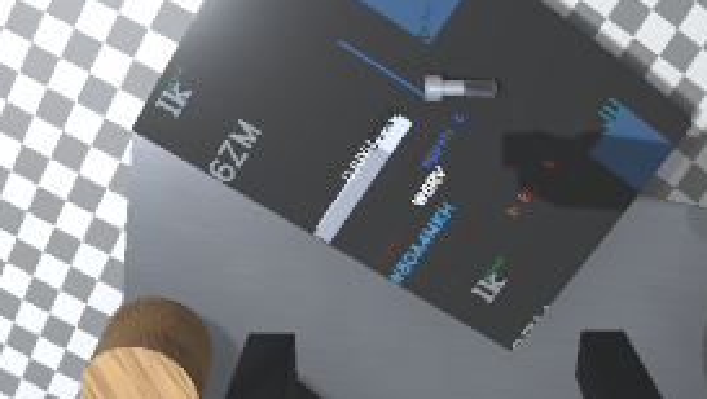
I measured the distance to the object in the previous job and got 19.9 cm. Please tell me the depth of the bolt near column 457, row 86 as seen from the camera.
30.4 cm
